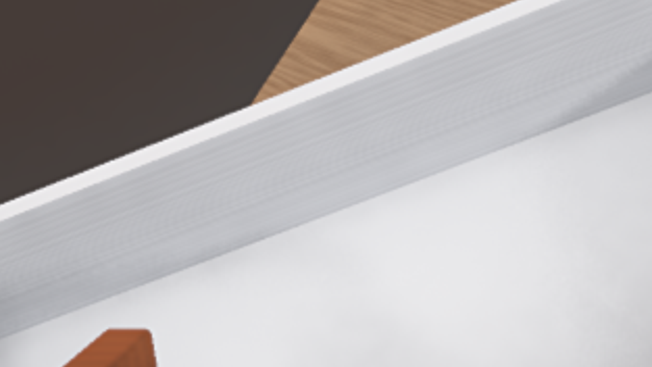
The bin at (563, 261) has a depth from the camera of 0.141 meters.
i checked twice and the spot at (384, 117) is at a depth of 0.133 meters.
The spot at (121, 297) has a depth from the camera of 0.194 meters.
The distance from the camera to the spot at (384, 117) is 0.133 meters.
